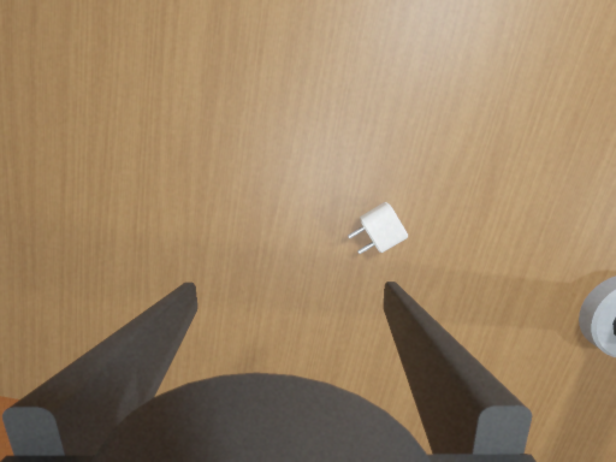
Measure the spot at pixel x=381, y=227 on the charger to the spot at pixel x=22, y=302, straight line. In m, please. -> 0.402m
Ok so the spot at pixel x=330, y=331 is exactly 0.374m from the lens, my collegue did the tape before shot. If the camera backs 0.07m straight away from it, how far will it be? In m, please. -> 0.444m
